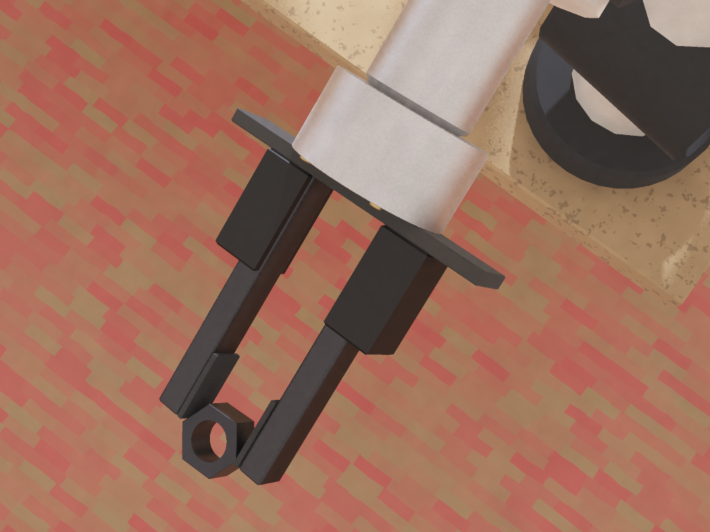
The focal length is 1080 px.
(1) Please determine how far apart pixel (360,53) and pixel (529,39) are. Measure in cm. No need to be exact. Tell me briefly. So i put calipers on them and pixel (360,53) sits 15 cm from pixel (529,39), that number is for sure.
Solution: Straight line: 15 cm.
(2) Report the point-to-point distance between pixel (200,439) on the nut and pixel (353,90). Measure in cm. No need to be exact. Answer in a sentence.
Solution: It comes to 19 cm.
